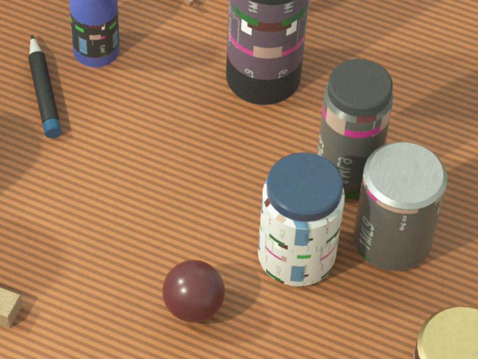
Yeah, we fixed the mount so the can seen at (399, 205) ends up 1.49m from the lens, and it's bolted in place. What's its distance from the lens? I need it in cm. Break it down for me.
Depth ≈ 149.0 cm (given)
No estimate is needed, so the answer is 149.0 cm.
